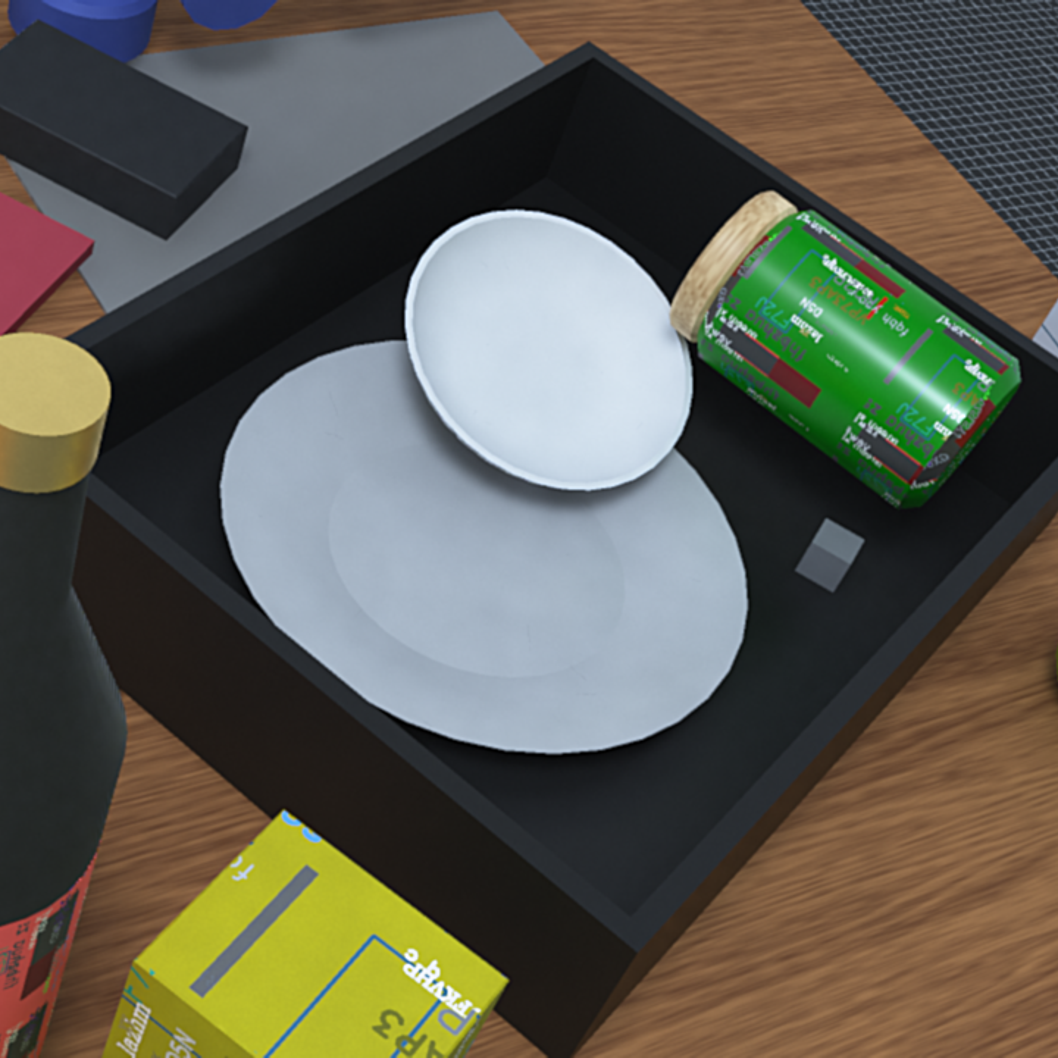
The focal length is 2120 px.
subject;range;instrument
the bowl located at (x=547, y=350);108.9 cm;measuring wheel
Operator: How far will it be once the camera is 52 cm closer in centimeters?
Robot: 56.9
